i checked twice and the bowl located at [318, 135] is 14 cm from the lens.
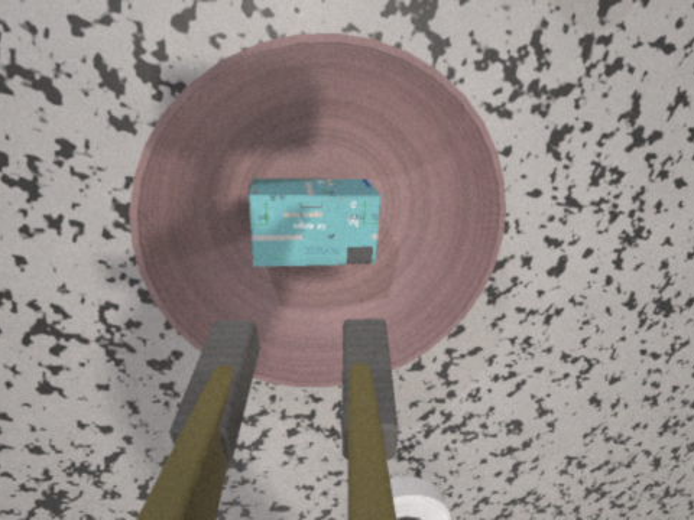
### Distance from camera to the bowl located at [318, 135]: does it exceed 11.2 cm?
yes

